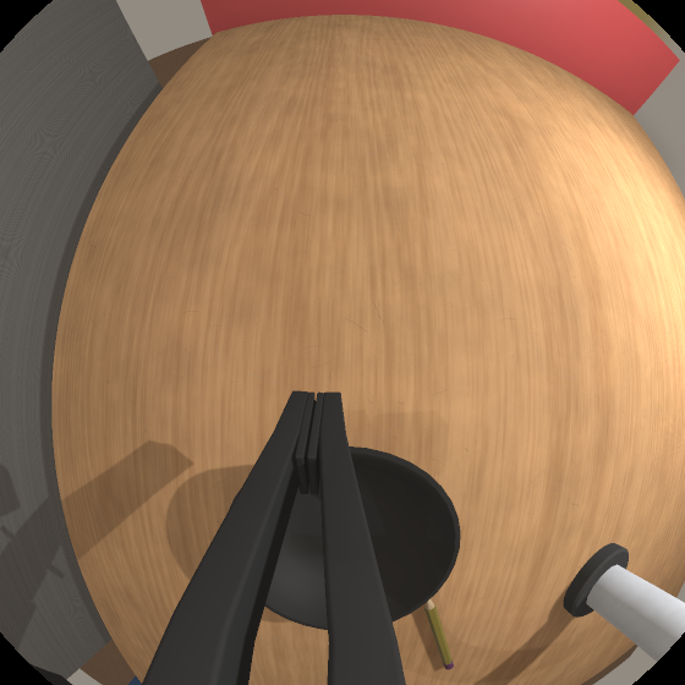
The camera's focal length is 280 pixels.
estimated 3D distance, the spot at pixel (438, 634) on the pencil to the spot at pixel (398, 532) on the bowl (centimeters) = 12.4
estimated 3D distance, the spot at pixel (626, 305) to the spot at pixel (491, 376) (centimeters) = 20.1
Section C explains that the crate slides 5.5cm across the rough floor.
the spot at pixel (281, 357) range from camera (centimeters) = 17.4
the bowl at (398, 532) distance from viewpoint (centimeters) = 14.9
